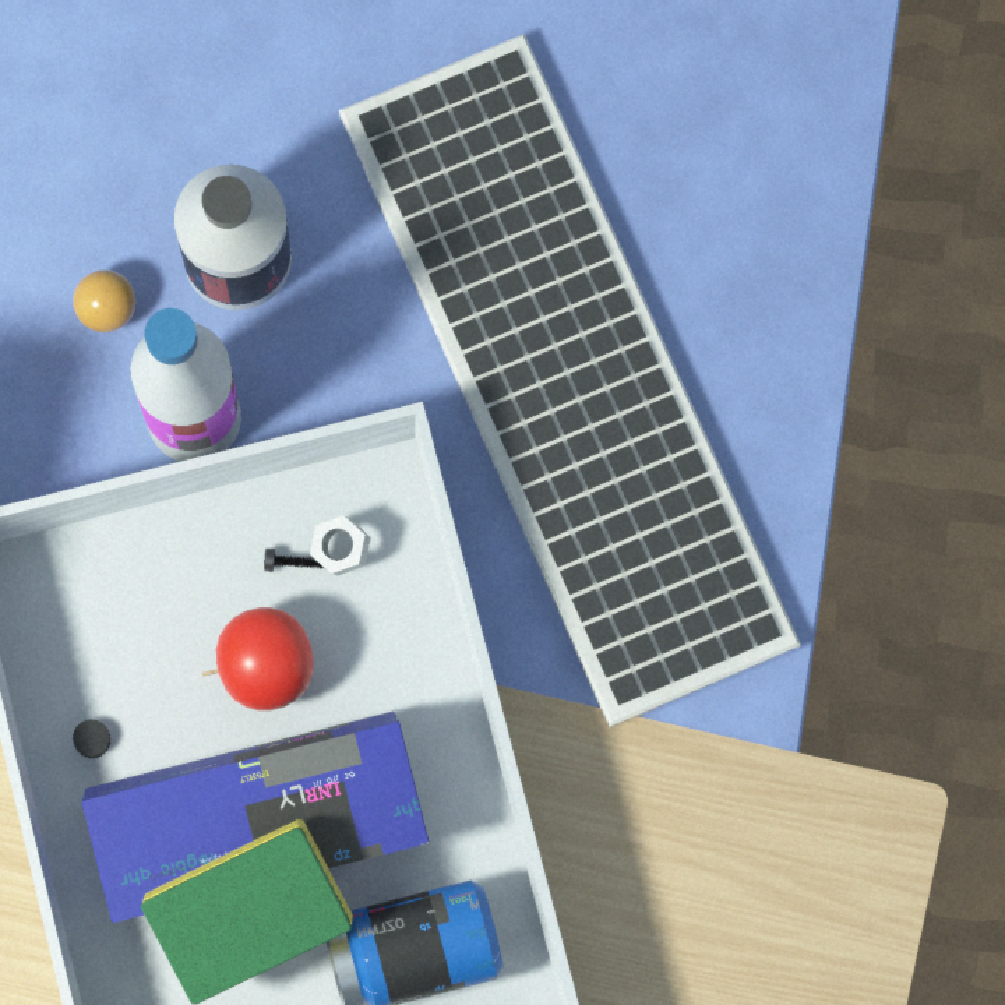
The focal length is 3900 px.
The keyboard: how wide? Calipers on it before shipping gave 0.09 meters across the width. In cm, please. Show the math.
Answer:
True span = 9.0 cm (given)
No estimate is needed, so the answer is 9.0 cm.
